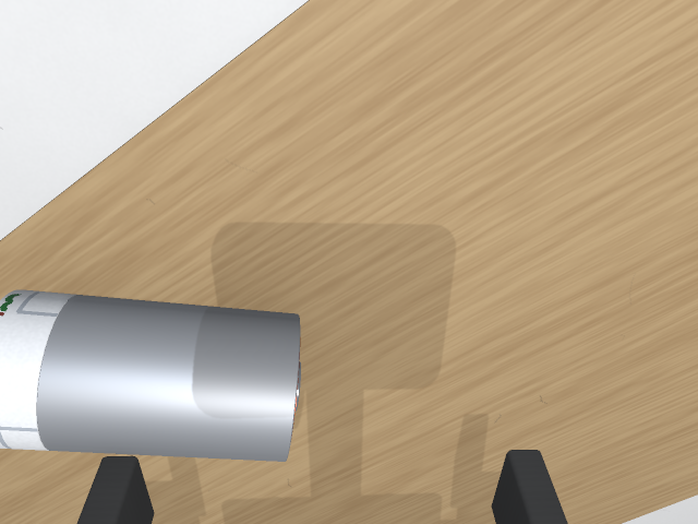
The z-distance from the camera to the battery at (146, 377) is 107 mm.
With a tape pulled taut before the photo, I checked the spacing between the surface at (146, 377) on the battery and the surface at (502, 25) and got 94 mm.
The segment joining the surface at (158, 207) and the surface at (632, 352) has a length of 129 mm.
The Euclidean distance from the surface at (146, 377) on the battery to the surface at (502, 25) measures 94 mm.
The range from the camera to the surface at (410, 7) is 98 mm.
